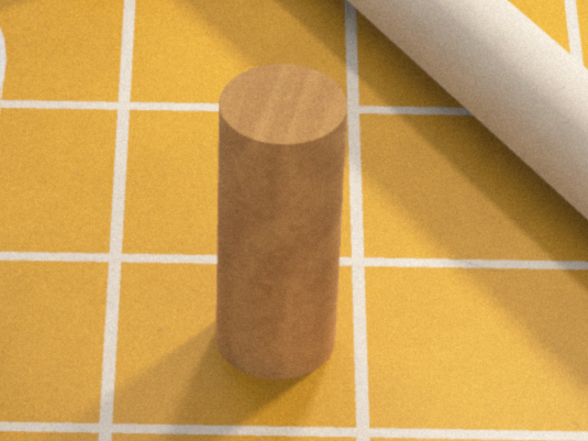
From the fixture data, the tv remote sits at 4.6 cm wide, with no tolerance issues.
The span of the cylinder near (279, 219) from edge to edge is 2.5 cm.
